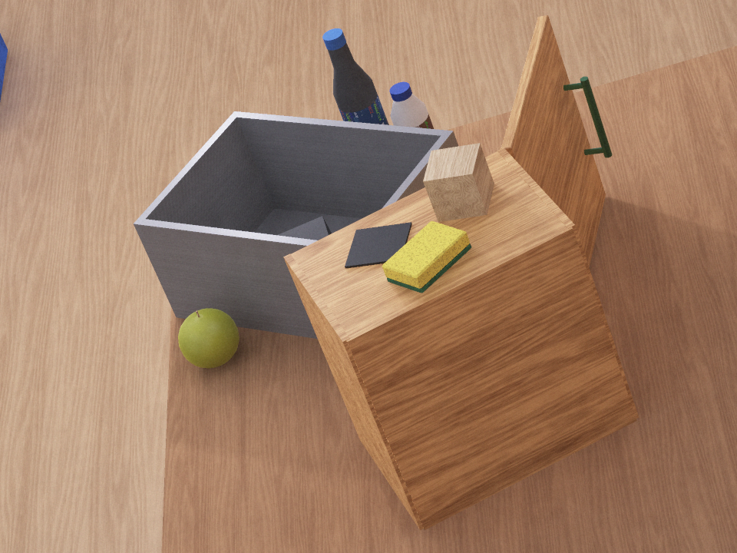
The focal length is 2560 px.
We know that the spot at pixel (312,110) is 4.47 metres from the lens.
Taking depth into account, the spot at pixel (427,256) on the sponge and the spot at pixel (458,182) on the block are 0.09 metres apart.
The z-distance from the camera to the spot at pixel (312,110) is 4.47 metres.
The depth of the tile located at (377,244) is 2.64 metres.
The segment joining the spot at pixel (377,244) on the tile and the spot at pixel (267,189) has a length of 0.61 metres.
